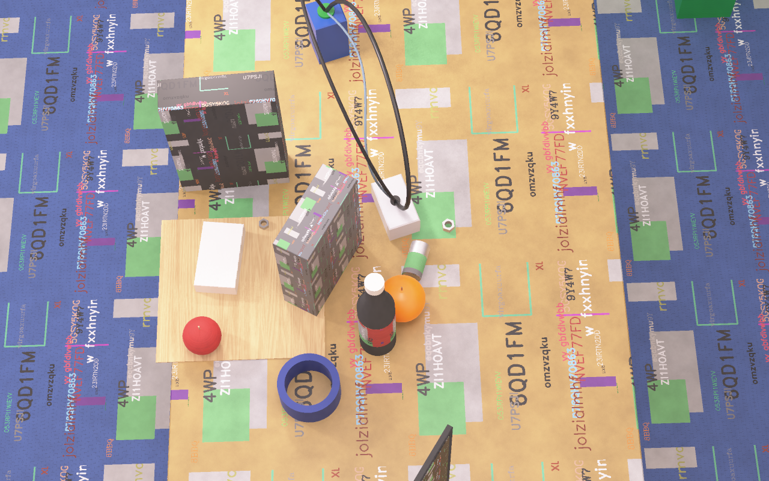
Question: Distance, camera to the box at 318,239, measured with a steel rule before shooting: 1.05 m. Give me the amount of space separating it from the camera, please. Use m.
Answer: 1.05 m

